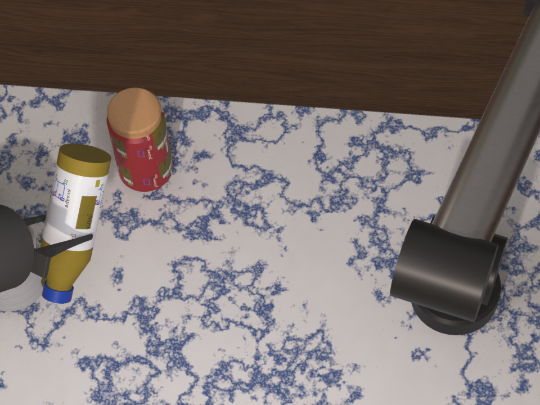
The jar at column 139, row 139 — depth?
1.72 m
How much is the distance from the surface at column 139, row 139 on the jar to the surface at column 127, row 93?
0.05 m
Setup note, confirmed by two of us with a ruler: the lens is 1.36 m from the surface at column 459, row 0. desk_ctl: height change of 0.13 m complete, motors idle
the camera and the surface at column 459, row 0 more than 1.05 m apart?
Yep
